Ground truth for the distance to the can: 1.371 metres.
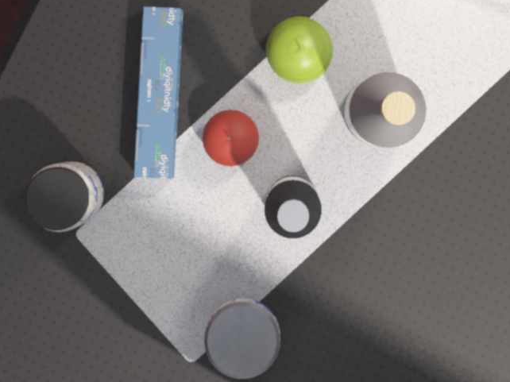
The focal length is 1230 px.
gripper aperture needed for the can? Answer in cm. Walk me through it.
Depth = 137.1 cm, as given
Edge pixels: (204, 338), (280, 338)
Size in the image = 280 - 204 = 76 px
Real size = depth * size in the image / focal length = 137.1 * 76 / 1230 = 8.5 cm
